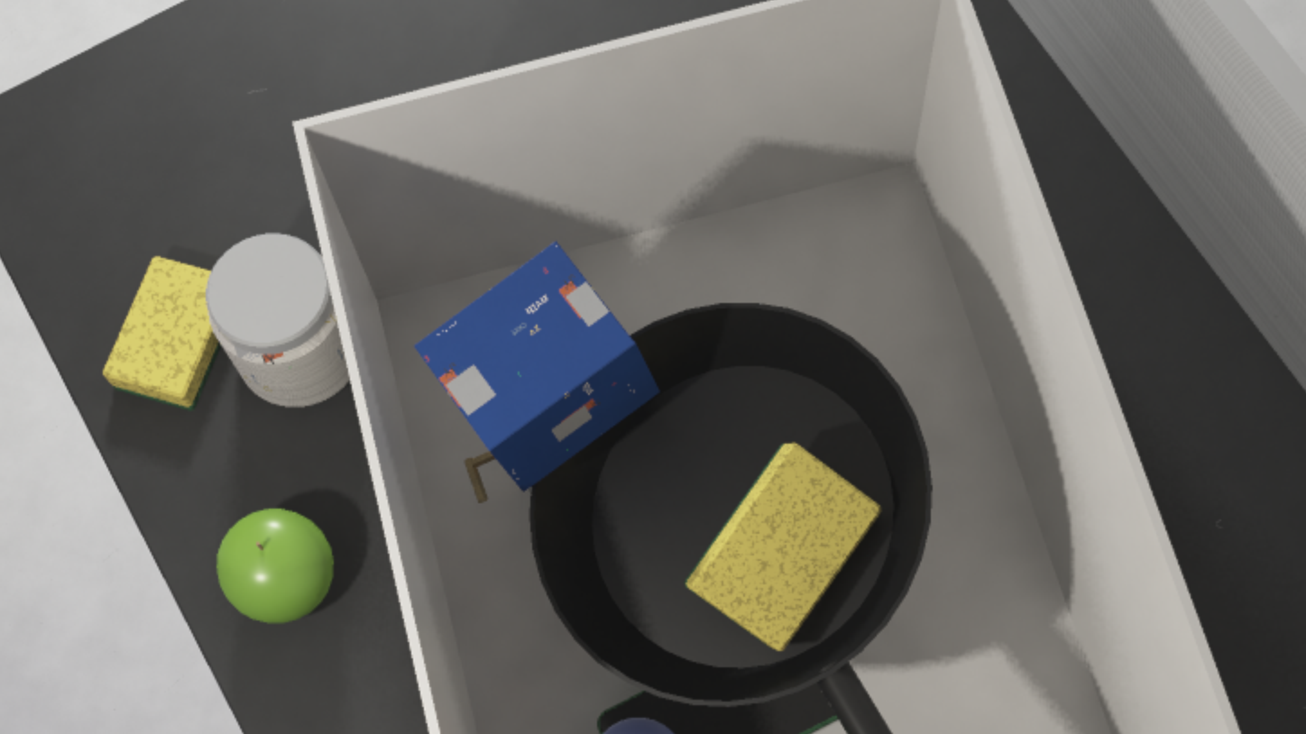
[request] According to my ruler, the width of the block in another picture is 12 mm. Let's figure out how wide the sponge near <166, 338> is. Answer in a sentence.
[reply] The physical width of the sponge near <166, 338> comes out to 67 mm.
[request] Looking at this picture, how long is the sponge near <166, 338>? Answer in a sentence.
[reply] The true length of the sponge near <166, 338>, not its pixel size, is 99 mm.
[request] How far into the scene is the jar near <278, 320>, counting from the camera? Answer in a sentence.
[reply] Along the camera's viewing axis, the jar near <278, 320> is 1143 mm out.
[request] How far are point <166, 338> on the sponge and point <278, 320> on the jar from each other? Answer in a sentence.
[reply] A straight line from point <166, 338> on the sponge to point <278, 320> on the jar would be 121 mm long.
